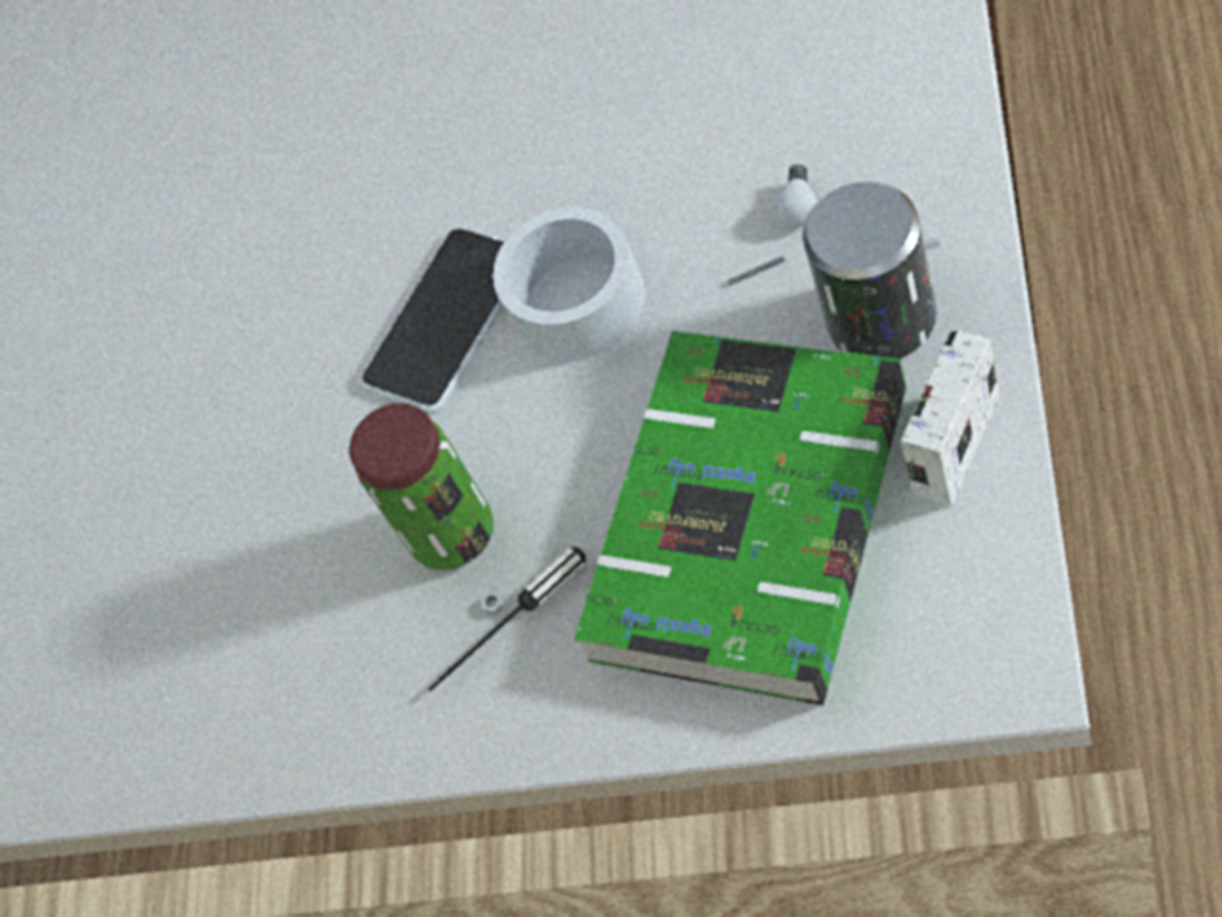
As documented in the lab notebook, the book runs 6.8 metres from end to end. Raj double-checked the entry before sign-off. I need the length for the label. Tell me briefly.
I think there's been a mix-up: it looks like 0.23 metres, not 6.8 metres.
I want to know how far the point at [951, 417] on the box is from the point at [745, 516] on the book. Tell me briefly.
About 0.14 metres apart.
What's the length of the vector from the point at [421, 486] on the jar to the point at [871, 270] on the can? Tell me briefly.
It's about 0.31 metres.
